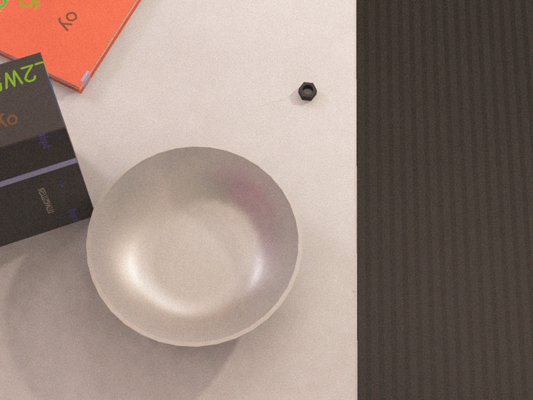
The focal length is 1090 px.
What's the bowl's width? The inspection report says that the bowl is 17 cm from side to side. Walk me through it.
Physical size = 17.0 cm (from the question)
Answer: 17.0 cm
